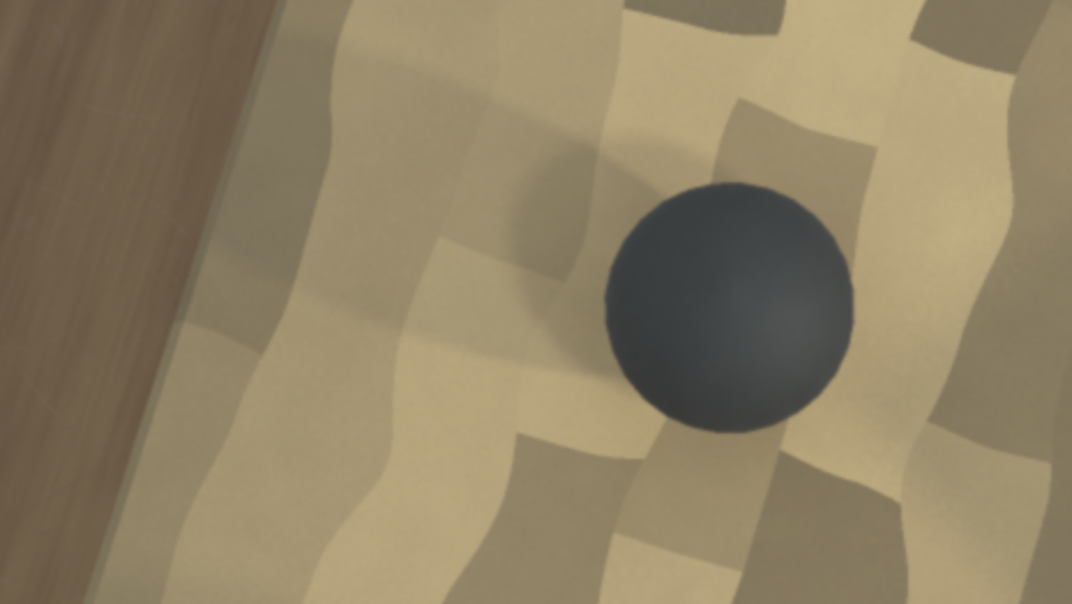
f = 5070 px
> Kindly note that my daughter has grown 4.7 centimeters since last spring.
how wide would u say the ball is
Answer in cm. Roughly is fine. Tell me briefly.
Approximately 4 centimeters.
